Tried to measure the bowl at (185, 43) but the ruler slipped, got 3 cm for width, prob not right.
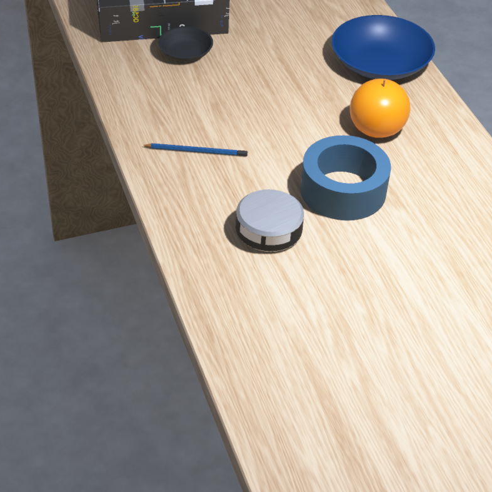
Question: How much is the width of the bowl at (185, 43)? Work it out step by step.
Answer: Depth ~ 165.1 cm
Opposite edges: (158, 44), (212, 44)
Apparent size = 212 - 158 = 54 px
Focal length ~ 1090 px
True size = depth * apparent size / focal length = 165.1 * 54 / 1090 = 8.2 cm
